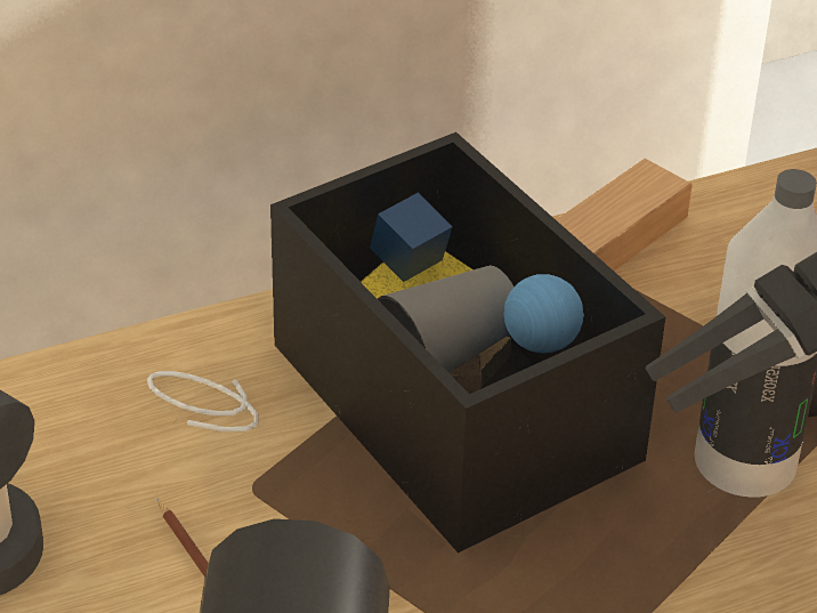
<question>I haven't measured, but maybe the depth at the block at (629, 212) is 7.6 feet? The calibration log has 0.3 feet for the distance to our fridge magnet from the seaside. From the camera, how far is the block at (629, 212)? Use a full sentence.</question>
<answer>The block at (629, 212) sits 6.3 feet from the camera.</answer>
